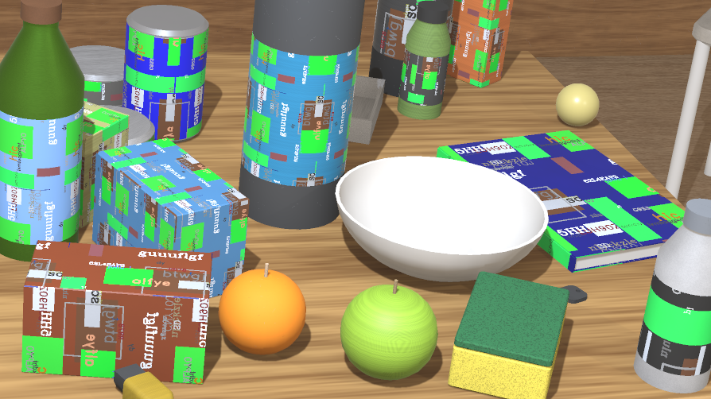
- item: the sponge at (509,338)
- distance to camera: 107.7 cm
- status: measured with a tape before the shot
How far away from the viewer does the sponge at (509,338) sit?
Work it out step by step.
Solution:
Distance = 107.7 cm (your figure)
So the depth is 107.7 cm.
